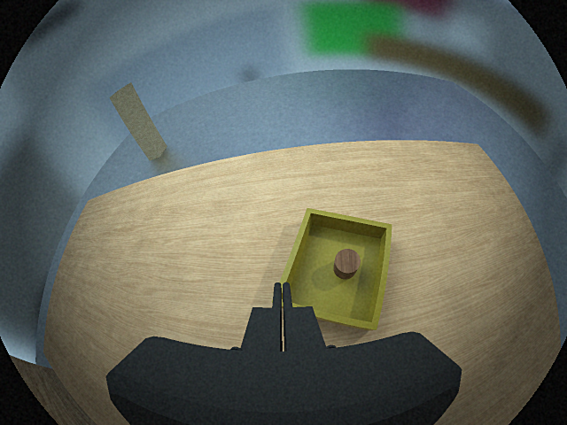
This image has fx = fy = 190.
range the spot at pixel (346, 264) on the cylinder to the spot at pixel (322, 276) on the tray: 43 mm
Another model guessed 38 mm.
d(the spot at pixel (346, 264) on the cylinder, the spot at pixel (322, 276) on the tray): 43 mm
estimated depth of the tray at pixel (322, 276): 253 mm
